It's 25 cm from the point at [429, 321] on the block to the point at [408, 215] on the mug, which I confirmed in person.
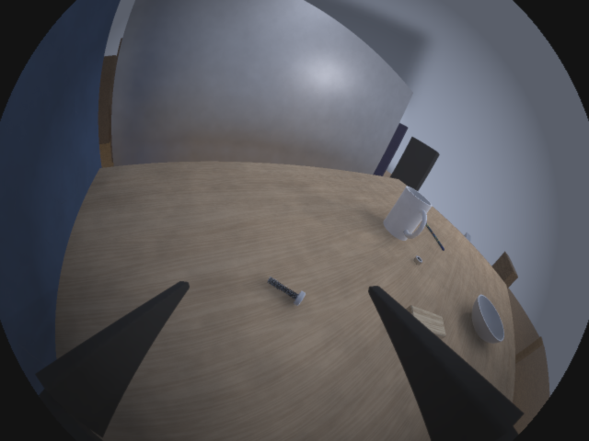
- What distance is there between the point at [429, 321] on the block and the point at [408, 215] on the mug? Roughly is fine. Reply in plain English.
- Straight-line distance, the point at [429, 321] on the block to the point at [408, 215] on the mug: 25 cm.
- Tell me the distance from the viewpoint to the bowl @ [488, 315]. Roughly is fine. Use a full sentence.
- In camera coordinates, the bowl @ [488, 315] has a depth of 26 cm.
